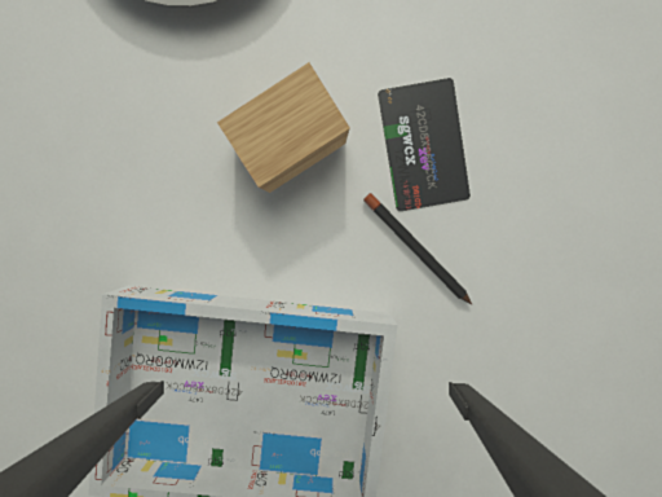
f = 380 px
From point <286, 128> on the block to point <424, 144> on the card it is 10.3 cm.
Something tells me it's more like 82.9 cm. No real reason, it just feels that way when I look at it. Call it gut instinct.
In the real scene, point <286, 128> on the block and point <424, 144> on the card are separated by 10.3 cm, point to point.
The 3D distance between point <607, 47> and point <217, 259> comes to 31.2 cm.
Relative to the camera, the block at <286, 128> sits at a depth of 21.9 cm.
